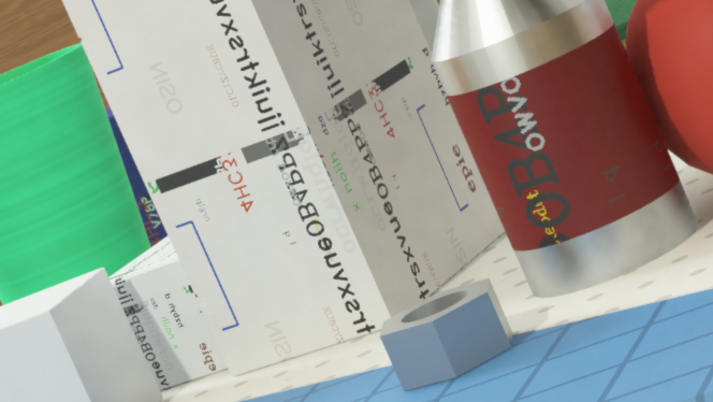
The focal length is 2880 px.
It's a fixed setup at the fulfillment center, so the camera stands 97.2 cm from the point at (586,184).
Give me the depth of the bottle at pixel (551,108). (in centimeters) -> around 96.8 cm
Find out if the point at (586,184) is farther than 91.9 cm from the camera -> yes
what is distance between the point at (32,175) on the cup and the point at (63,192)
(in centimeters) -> around 1.6 cm
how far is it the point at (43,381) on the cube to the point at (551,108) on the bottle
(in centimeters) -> around 22.8 cm
